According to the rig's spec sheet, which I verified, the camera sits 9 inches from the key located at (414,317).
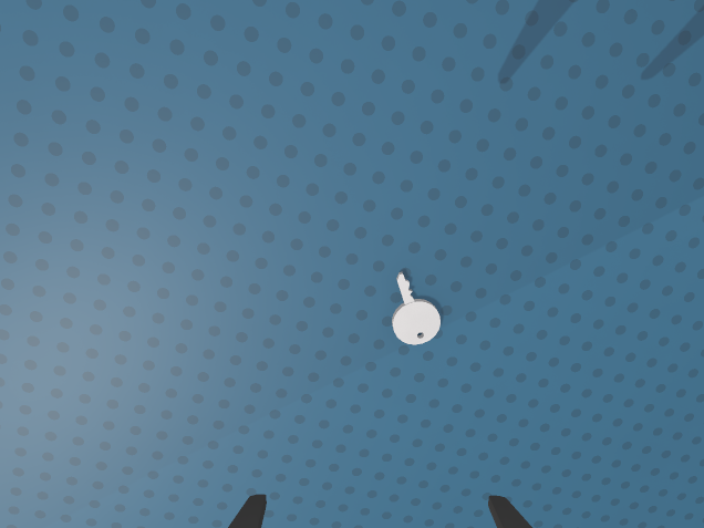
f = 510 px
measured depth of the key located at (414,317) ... 9 inches
